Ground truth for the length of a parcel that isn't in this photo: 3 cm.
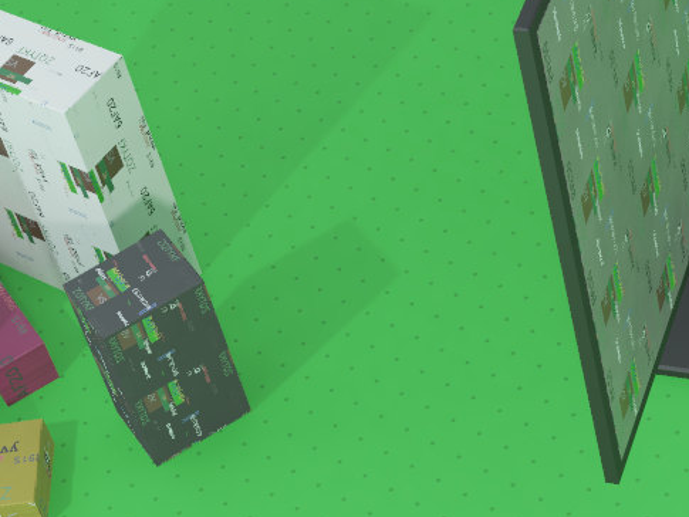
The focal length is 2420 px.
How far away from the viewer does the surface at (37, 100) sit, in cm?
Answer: 154
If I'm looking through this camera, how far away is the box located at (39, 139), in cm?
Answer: 157
